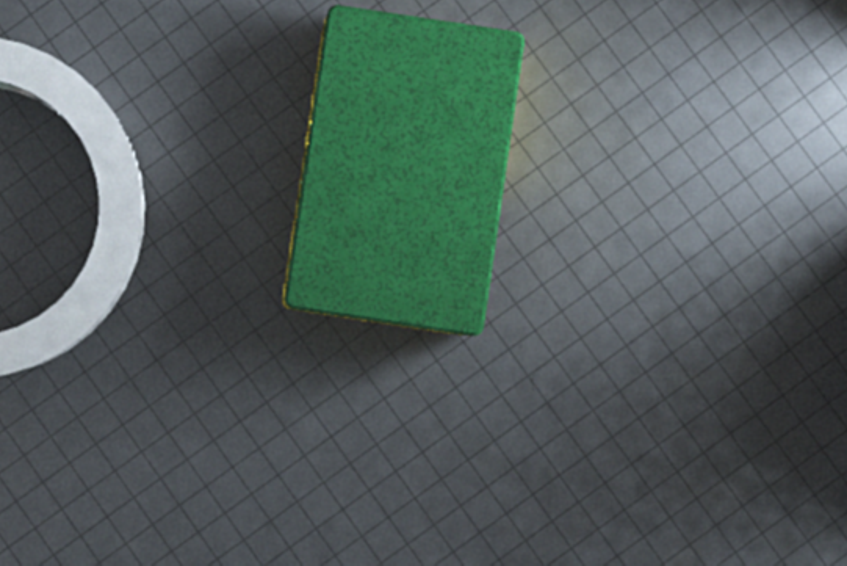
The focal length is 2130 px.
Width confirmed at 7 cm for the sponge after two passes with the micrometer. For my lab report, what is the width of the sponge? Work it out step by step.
Real size ≈ 7.0 cm (as stated)
There's nothing to calculate: the width is 7.0 cm.
